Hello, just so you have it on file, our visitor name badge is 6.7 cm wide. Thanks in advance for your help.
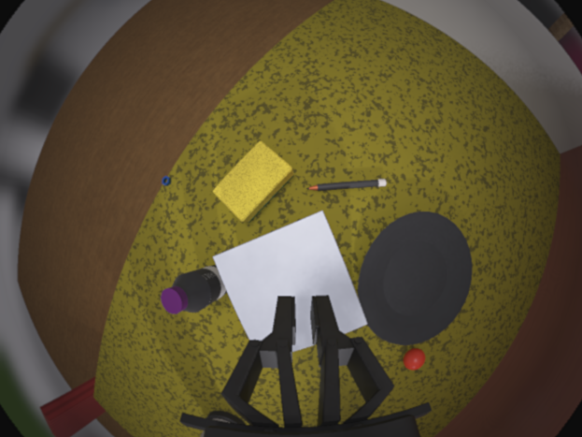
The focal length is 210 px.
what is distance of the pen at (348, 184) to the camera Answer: In camera coordinates, the pen at (348, 184) has a depth of 30.6 cm.
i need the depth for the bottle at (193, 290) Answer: Along the camera's viewing axis, the bottle at (193, 290) is 22.1 cm out.
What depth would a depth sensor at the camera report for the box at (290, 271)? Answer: The range from the camera to the box at (290, 271) is 22.1 cm.
